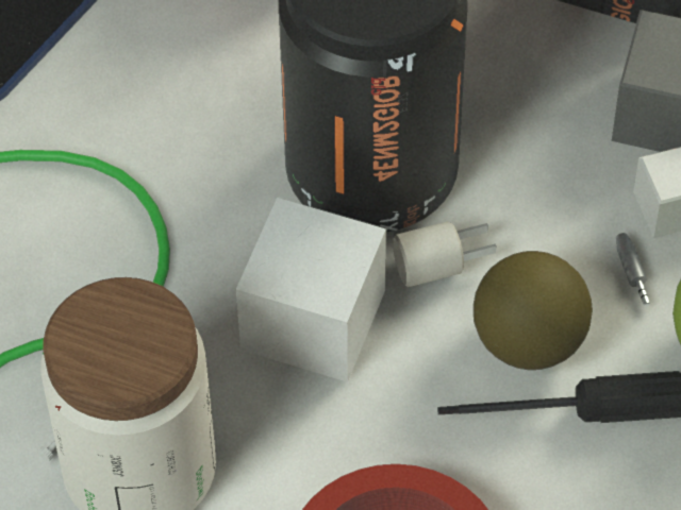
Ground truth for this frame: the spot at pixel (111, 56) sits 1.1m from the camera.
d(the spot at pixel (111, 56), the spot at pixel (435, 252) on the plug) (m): 0.183
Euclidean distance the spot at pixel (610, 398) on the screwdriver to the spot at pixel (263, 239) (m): 0.151
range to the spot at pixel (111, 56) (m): 1.1
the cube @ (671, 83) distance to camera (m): 1.038
